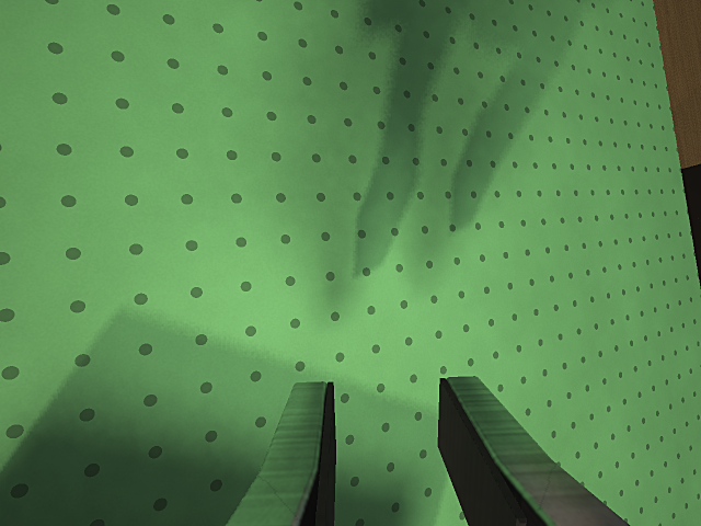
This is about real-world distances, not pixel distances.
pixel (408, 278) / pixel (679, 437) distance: 24.4 cm
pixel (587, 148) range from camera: 20.5 cm
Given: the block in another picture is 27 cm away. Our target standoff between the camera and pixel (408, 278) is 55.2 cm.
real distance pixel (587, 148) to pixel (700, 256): 158.1 cm
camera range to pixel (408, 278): 14.4 cm
